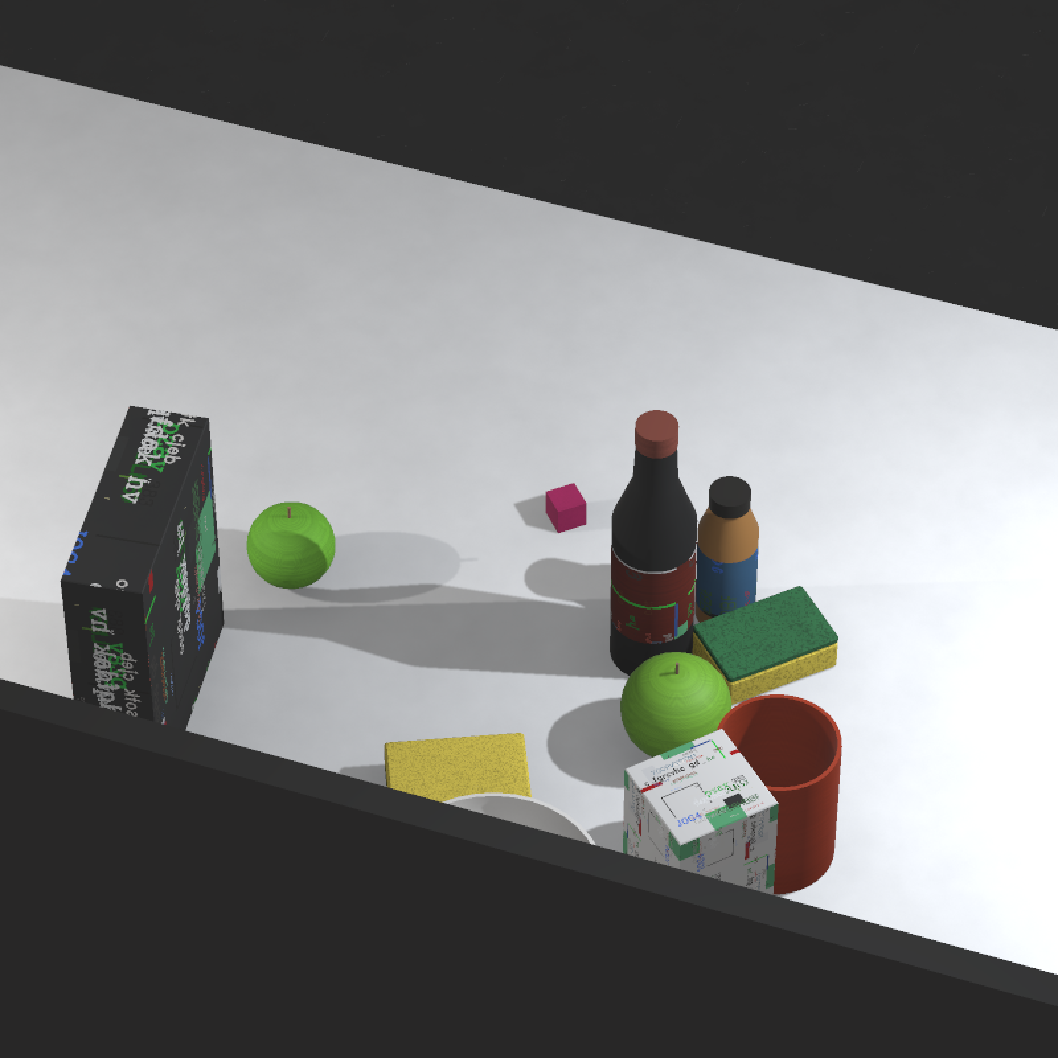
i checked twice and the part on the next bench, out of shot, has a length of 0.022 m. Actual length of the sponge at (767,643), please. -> Looks like 0.1 m.
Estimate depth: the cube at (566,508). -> Depth: 3.4 m.
